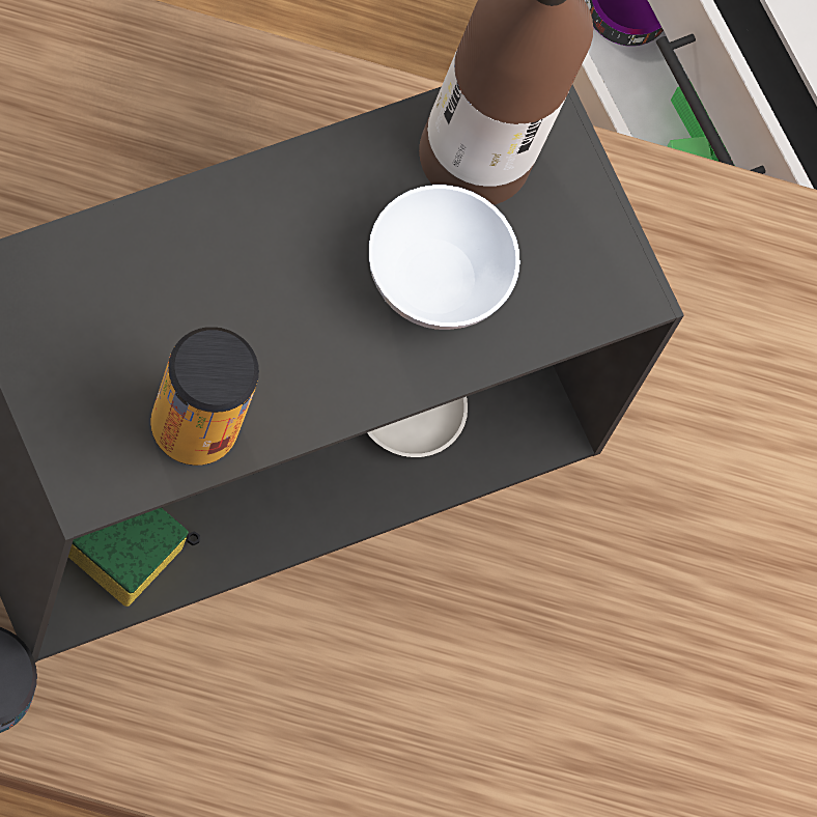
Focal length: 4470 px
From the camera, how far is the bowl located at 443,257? Maybe 3.4 m.
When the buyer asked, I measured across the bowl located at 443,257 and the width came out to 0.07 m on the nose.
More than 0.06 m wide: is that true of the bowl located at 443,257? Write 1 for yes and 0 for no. 1
